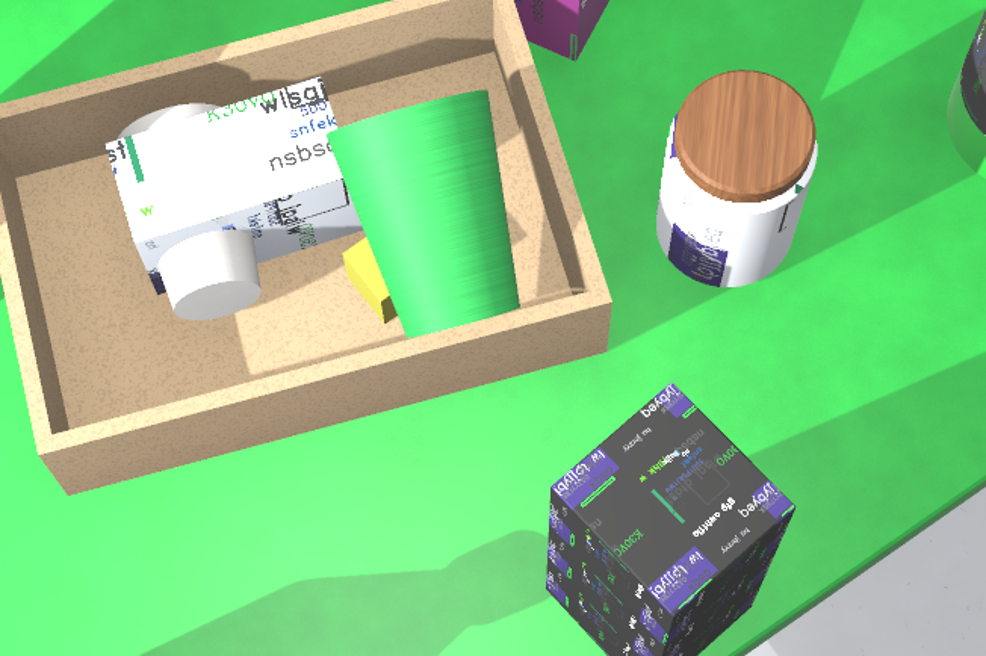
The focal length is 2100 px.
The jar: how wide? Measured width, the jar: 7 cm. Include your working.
Actual size ≈ 7.0 cm (from the question)
Answer: 7.0 cm
